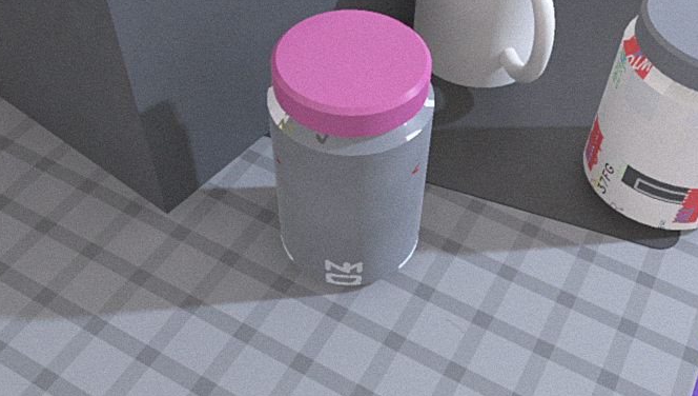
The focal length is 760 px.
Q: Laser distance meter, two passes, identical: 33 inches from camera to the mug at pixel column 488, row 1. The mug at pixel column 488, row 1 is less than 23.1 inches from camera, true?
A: No
